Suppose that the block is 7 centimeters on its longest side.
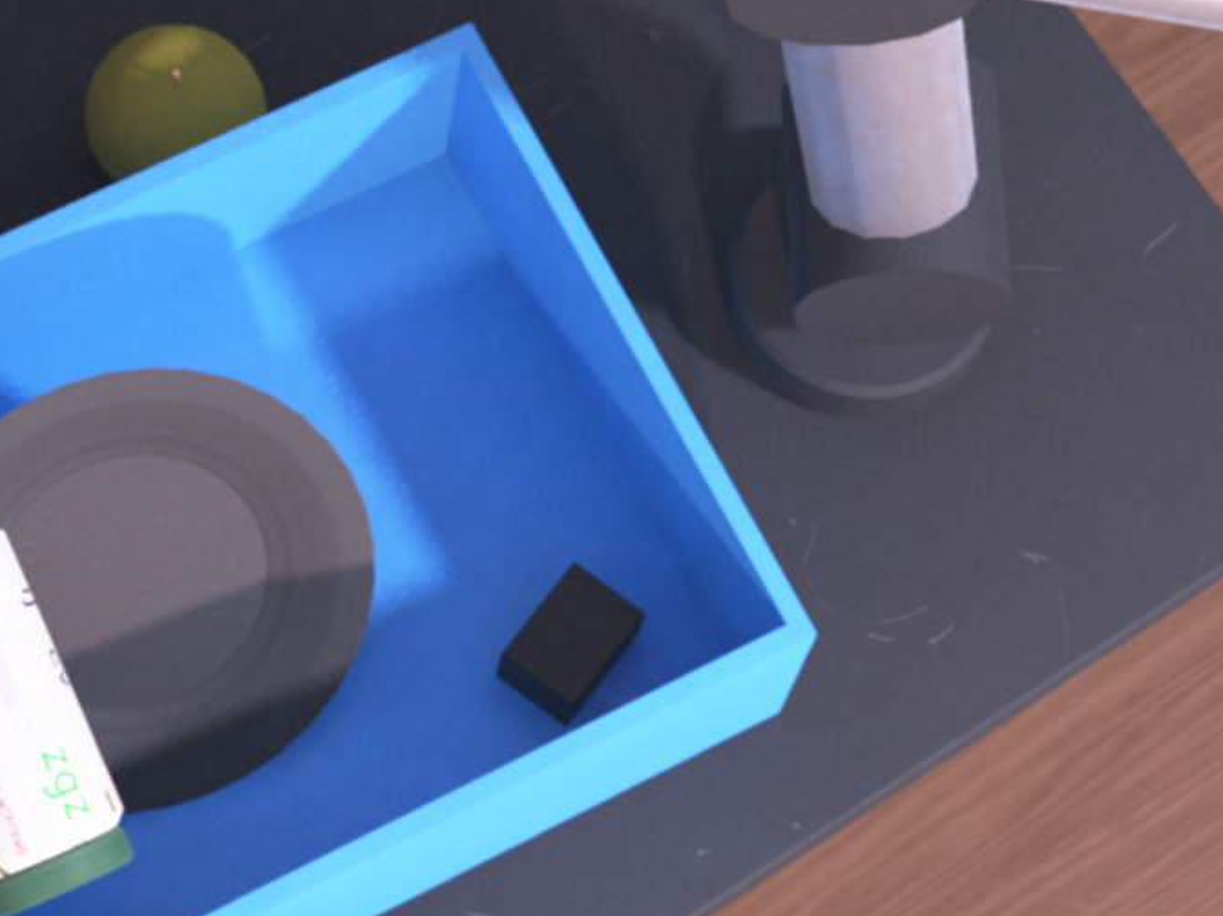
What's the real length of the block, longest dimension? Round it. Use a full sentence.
Along its longest axis, the block measures 7 centimeters.
